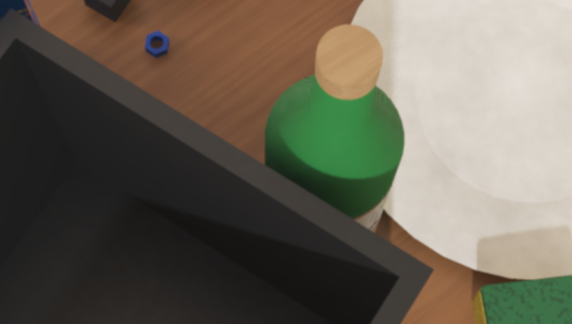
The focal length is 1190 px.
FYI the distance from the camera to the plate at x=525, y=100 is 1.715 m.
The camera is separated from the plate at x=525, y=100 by 1.715 m.
